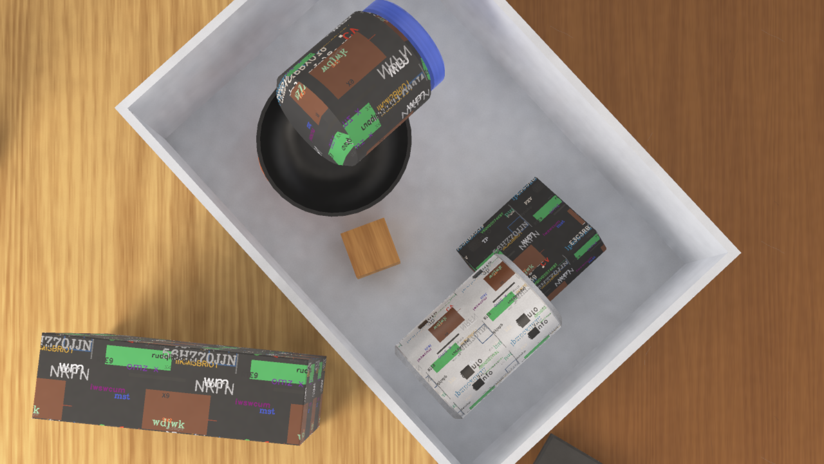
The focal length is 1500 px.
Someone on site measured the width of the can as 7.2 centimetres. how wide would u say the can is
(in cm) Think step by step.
Physical size ≈ 7.2 cm (from the question)
No estimate is needed, so the answer is 7.2 cm.
